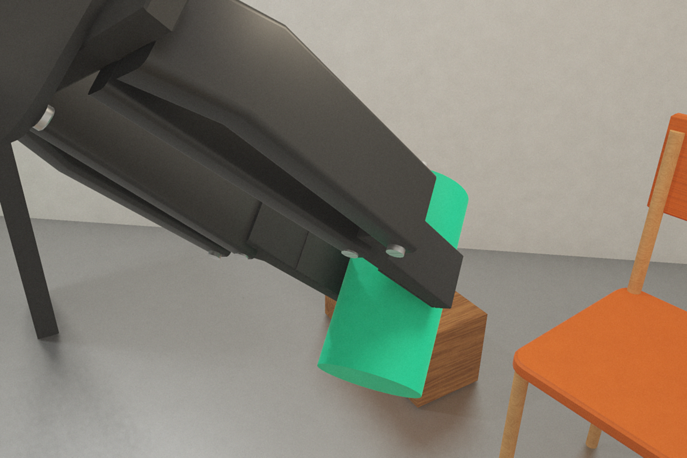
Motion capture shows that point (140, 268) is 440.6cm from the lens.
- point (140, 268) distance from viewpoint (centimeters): 440.6
